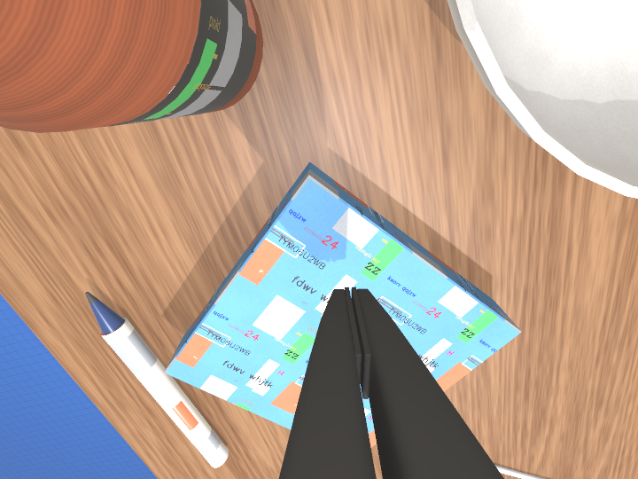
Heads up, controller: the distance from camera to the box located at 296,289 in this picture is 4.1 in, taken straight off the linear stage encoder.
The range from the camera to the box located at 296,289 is 4.1 in.
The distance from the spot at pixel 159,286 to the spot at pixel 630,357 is 8.9 in.
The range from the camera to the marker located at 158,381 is 5.5 in.
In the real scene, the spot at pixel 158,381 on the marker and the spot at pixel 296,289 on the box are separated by 3.5 in, point to point.
